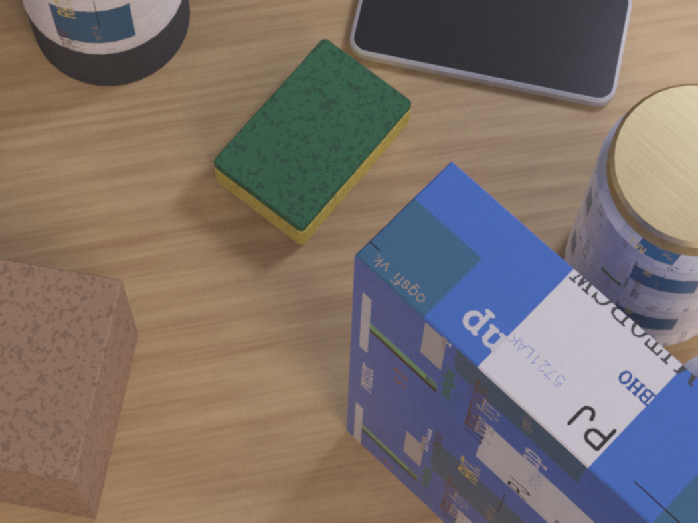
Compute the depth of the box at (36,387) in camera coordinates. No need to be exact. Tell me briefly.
Depth: 34 in.
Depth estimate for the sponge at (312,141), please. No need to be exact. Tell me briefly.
38 in.
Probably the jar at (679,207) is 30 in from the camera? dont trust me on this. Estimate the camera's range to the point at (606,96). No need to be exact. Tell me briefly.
40 in from the camera.
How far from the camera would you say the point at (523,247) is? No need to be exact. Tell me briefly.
Its depth is about 28 in.
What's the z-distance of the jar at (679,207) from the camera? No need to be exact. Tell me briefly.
33 in.
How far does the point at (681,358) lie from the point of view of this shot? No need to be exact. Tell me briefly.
Roughly 38 in from the viewpoint.
